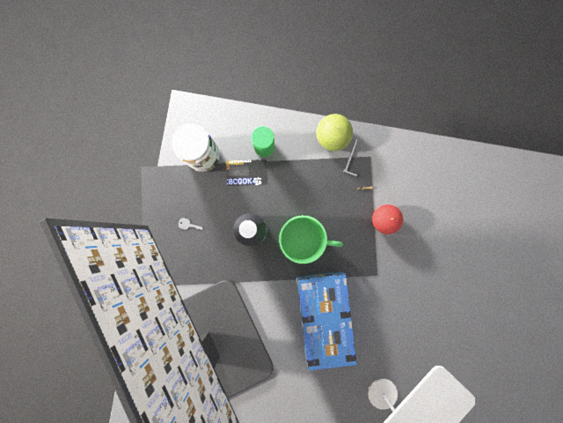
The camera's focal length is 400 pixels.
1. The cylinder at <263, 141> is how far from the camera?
approx. 781 millimetres
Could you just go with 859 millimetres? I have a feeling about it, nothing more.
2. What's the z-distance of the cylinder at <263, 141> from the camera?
approx. 781 millimetres
